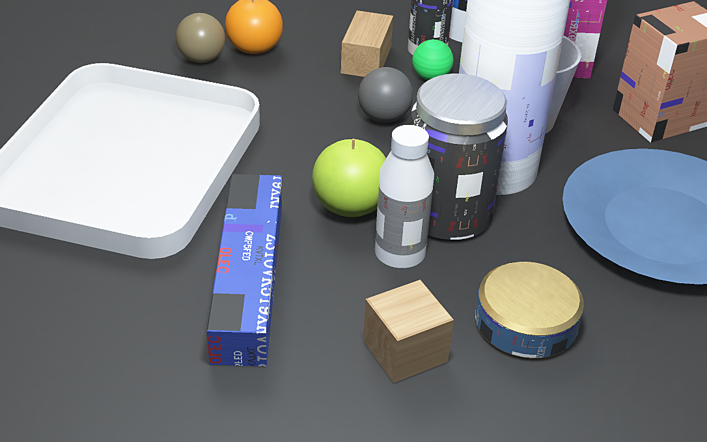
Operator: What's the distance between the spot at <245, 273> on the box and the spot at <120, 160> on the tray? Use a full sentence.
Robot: From the spot at <245, 273> on the box to the spot at <120, 160> on the tray it is 24.2 cm.
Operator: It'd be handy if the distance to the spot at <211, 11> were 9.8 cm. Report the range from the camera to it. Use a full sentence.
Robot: The z-distance from the camera to the spot at <211, 11> is 124.8 cm.
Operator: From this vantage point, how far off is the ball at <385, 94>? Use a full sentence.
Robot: Relative to the camera, the ball at <385, 94> sits at a depth of 104.2 cm.
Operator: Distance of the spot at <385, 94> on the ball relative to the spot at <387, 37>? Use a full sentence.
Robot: The spot at <385, 94> on the ball and the spot at <387, 37> are 13.8 cm apart.
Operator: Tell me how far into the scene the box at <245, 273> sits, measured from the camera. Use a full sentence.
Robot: The camera is separated from the box at <245, 273> by 84.3 cm.
